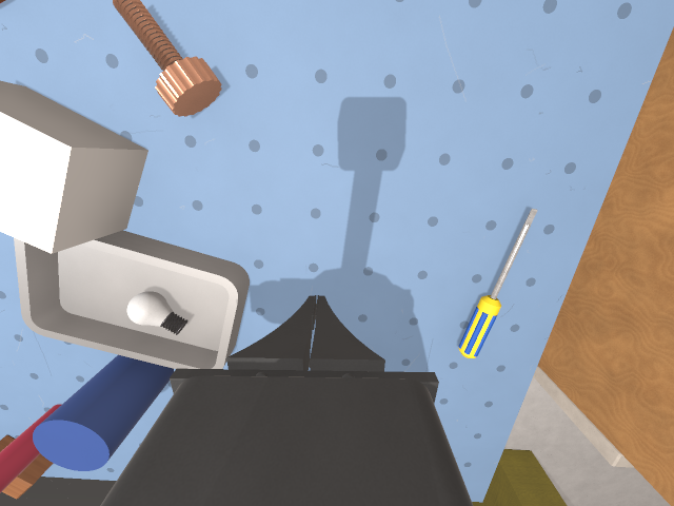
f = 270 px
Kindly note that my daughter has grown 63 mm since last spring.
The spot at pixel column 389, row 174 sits 163 mm from the camera.
